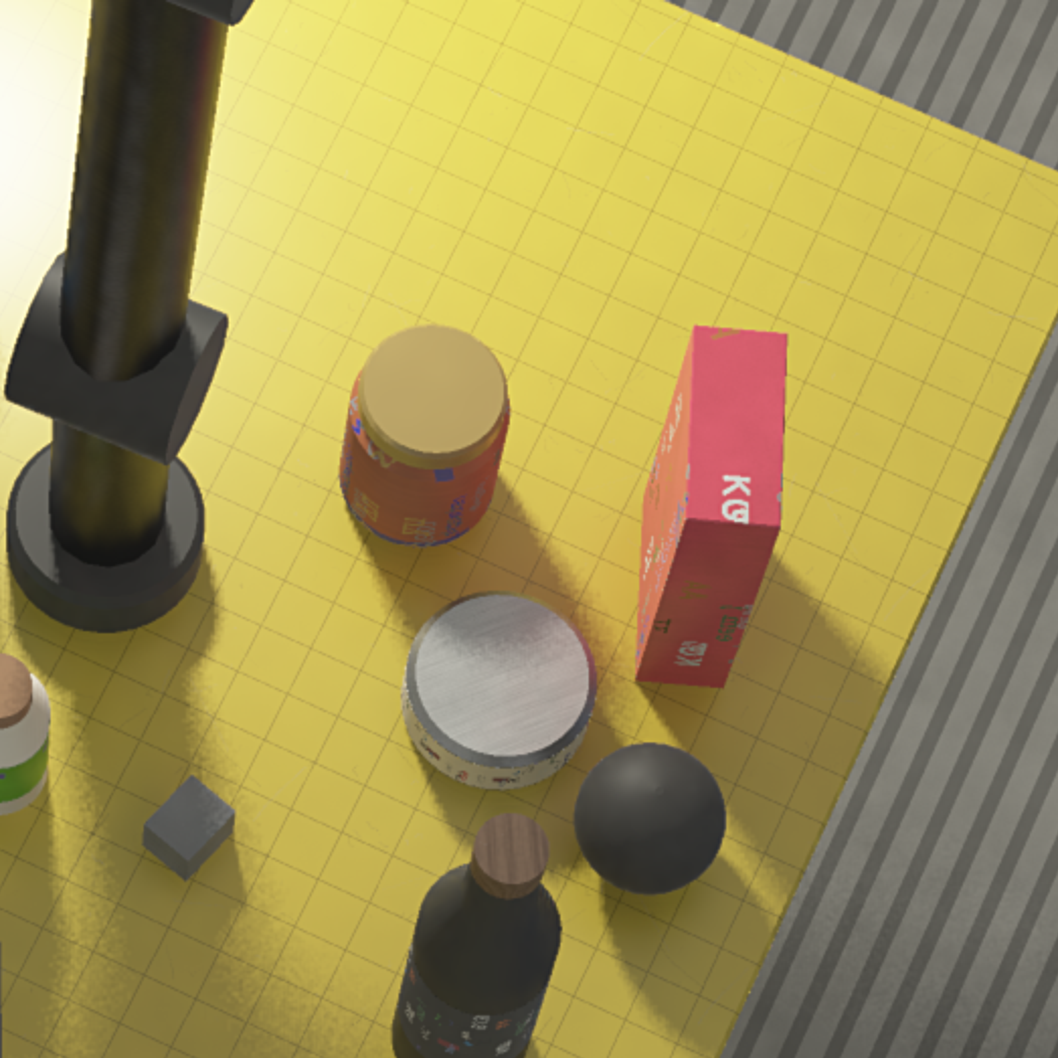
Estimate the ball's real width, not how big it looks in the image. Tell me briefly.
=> Probably around 0.06 meters.
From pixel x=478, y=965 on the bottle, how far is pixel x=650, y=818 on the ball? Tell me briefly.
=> Straight line: 0.16 meters.
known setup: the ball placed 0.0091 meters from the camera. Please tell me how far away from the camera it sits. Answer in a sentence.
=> I think there's been a mix-up: it looks like 2.24 meters, not 0.0091 meters.
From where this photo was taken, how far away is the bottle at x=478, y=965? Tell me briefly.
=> 2.12 meters from the camera.
